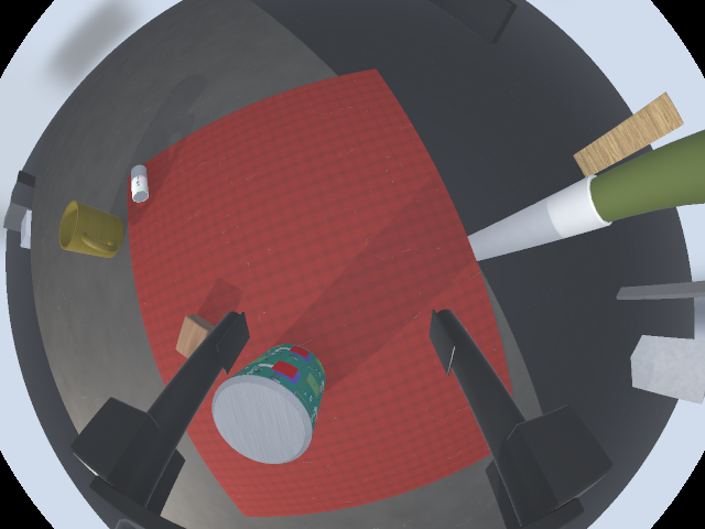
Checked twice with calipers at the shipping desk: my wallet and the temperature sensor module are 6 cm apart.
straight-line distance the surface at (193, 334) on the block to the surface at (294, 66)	39 cm
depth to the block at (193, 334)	22 cm
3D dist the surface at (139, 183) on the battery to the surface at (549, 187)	170 cm
